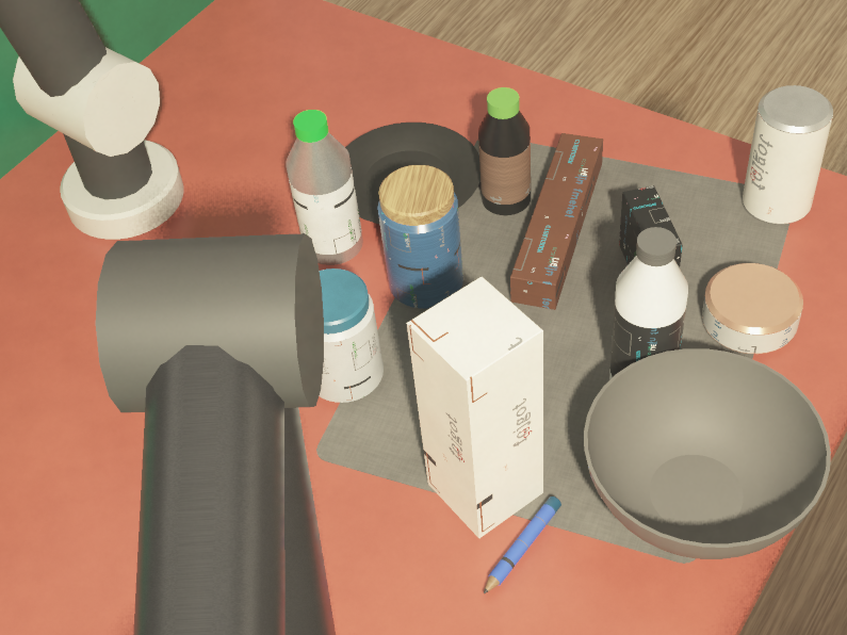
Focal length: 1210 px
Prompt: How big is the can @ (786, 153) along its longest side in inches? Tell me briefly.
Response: Roughly 5.2 inches at its longest.

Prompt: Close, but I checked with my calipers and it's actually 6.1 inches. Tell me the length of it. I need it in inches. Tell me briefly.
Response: 6.1 inches.

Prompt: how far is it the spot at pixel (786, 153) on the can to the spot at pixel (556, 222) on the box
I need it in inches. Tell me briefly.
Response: 10.1 inches

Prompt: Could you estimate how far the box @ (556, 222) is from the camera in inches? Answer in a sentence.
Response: The depth is 53.2 inches.

